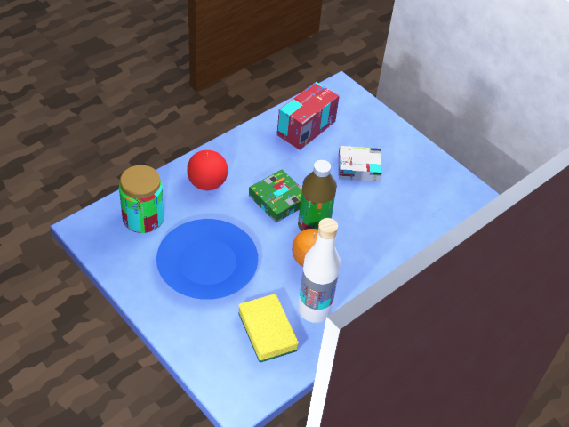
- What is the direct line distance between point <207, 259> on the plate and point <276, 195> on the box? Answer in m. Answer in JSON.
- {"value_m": 0.19}
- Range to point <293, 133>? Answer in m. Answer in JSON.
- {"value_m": 1.79}
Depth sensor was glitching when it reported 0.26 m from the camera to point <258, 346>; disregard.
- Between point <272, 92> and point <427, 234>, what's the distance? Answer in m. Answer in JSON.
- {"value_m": 1.7}
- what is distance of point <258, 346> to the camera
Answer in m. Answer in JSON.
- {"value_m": 1.46}
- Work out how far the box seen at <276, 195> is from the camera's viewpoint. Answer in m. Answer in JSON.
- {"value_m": 1.69}
